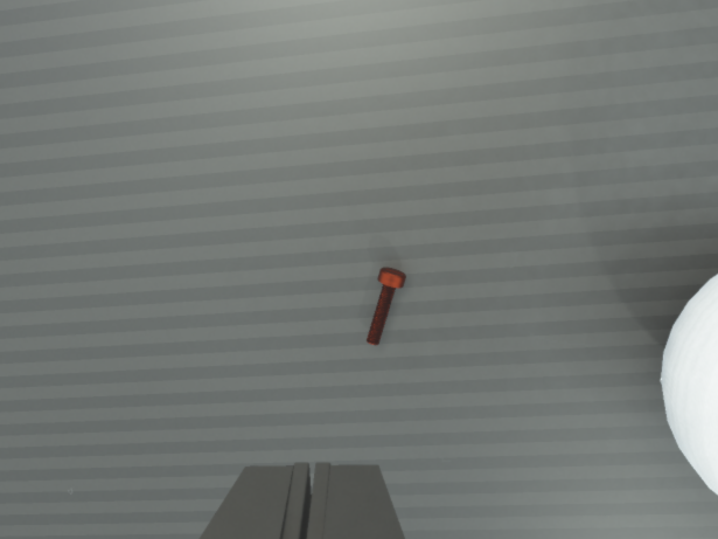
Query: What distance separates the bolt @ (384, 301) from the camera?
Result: 184 millimetres
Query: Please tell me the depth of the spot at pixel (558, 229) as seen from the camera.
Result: 179 millimetres
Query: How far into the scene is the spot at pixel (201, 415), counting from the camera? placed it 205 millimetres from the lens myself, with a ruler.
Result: 205 millimetres
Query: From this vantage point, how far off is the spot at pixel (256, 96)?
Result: 180 millimetres
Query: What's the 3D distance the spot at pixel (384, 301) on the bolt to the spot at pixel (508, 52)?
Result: 73 millimetres
